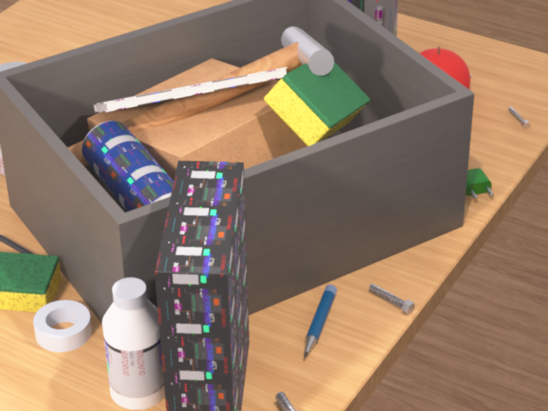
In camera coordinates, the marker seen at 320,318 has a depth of 1.386 m.
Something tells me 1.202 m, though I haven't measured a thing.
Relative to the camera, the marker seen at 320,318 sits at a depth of 1.386 m.
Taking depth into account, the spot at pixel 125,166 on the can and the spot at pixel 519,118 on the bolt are 0.542 m apart.
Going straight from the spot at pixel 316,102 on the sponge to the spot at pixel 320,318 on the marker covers 0.213 m.
